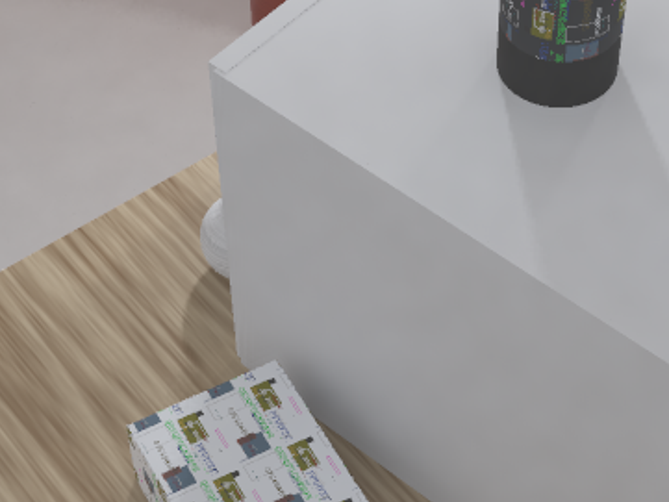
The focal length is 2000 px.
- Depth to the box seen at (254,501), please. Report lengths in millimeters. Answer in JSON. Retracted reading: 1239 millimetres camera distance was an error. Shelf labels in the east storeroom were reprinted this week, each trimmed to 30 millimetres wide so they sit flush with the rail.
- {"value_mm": 1336}
